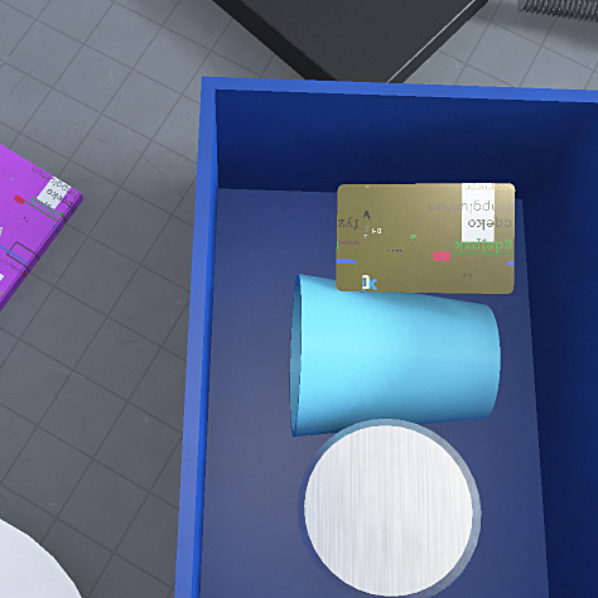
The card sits 16.8 inches from the camera.
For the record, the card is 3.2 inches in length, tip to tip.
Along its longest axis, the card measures 3.2 inches.
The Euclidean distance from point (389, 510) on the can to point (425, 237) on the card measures 5 inches.
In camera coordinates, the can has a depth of 15 inches.
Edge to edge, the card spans 2 inches.
